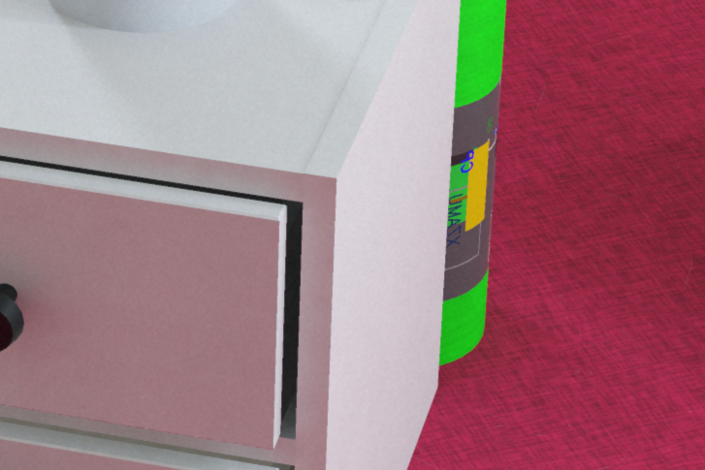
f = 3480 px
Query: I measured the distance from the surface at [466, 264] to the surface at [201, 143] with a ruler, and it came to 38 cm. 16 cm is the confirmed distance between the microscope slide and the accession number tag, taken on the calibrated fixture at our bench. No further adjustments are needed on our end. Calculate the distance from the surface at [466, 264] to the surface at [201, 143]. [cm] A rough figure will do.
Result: 38
